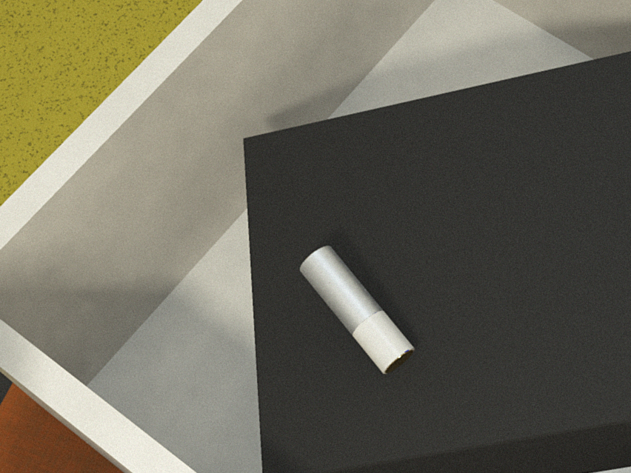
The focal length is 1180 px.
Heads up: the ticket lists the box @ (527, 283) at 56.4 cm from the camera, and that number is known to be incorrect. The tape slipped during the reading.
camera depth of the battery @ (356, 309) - 41.8 cm
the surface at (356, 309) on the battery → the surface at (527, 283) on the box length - 6.3 cm
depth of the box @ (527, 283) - 42.6 cm
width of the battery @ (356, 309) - 1.4 cm
